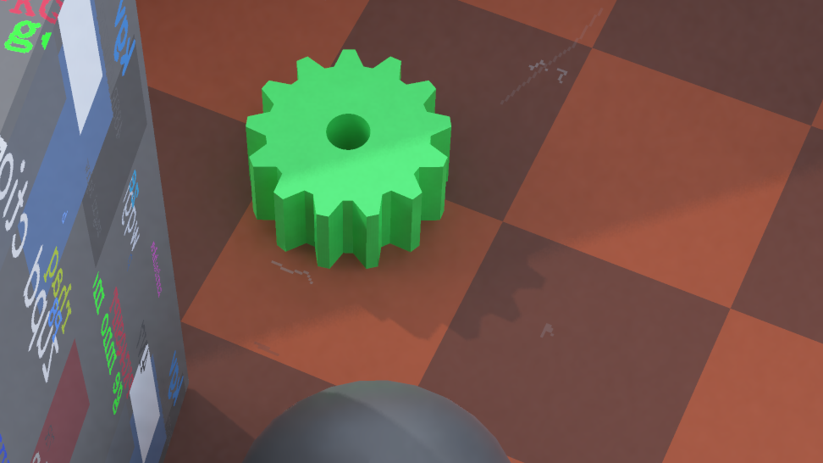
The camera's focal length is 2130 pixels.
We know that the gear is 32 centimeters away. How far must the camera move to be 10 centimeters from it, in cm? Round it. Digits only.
22
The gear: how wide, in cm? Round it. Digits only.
3
